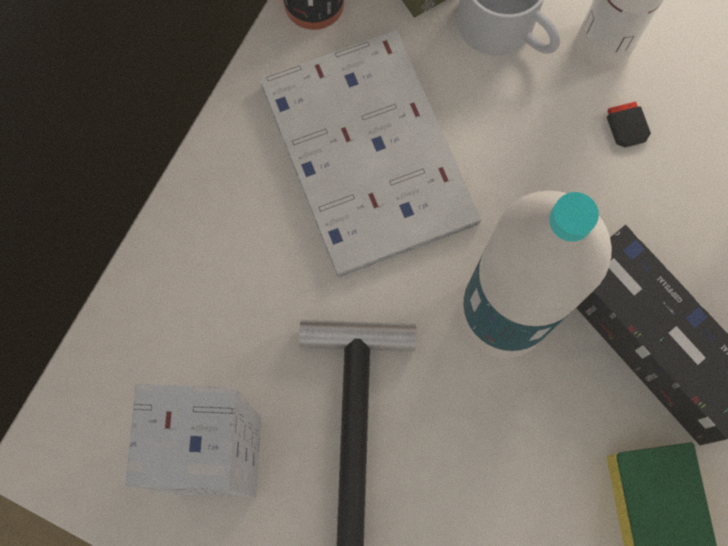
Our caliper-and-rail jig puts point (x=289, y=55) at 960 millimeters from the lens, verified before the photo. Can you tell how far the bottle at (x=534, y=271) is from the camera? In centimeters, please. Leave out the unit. 64.8
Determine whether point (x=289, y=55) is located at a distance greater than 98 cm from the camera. No.
